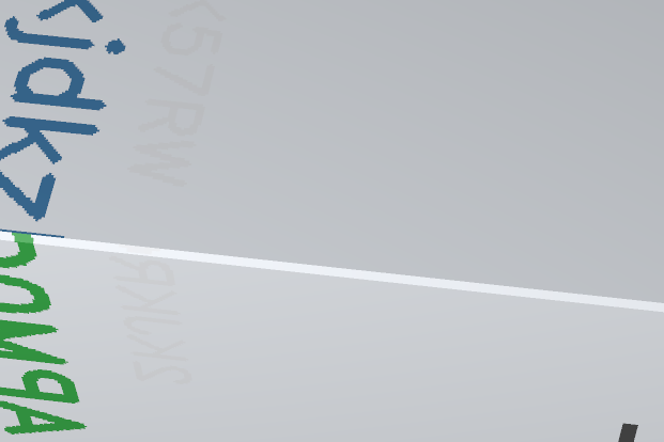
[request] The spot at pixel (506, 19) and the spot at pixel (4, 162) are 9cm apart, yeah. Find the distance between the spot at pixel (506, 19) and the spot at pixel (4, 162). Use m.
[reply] 0.09 m
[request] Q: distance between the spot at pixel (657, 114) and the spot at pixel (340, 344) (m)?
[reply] 0.066 m
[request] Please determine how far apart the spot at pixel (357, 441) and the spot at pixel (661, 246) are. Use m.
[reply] 0.075 m
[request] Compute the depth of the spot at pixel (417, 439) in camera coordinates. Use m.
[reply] 0.312 m
